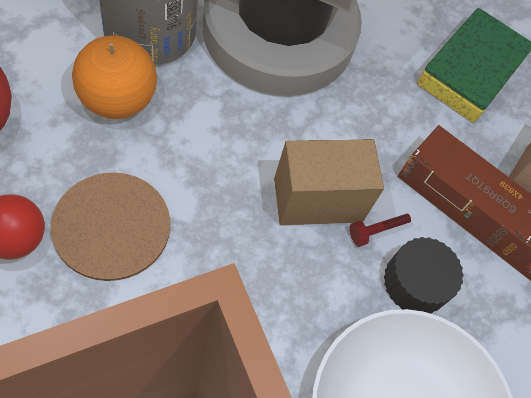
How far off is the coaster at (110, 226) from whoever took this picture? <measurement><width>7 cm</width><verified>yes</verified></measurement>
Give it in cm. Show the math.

Actual size ≈ 7.0 cm (given)
Opposite edges: (51, 226), (170, 226)
Size in the image = 170 − 51 = 119 px
Focal length ≈ 660 px
Distance = focal length × actual size ÷ size in the image = 660 × 7.0 ÷ 119 = 38.8 cm
